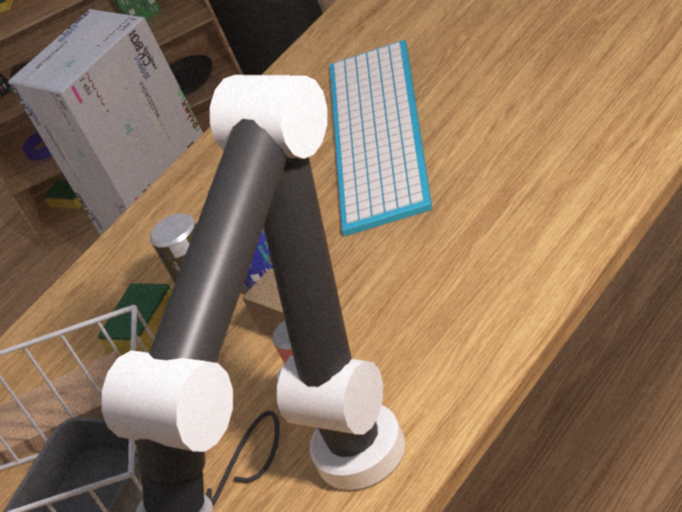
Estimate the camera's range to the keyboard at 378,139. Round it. 2.1 meters
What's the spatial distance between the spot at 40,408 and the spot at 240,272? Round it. 0.6 meters
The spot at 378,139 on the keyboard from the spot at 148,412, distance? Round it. 0.9 meters
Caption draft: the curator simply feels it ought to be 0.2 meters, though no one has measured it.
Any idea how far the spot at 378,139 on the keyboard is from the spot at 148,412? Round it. 0.9 meters
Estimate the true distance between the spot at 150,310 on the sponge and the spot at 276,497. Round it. 0.4 meters
